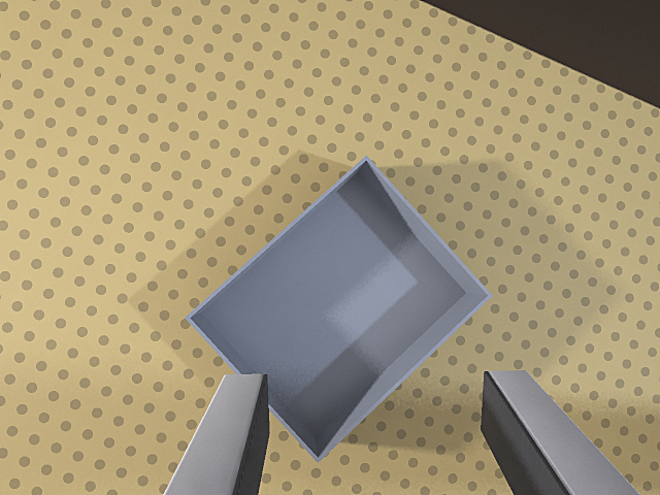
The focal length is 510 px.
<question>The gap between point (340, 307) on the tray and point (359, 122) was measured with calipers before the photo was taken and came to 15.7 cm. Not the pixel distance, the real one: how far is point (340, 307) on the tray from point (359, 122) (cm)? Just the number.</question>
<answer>15.7</answer>
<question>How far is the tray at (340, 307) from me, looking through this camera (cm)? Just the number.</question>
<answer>41.9</answer>
